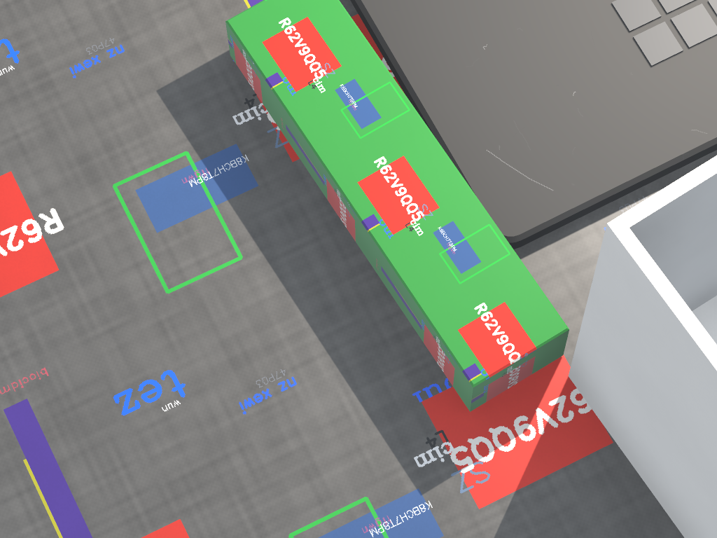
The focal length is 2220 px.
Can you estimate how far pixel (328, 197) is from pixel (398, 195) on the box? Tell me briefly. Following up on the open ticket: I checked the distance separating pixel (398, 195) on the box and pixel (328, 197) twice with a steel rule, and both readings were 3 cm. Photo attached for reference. It's 3 cm.
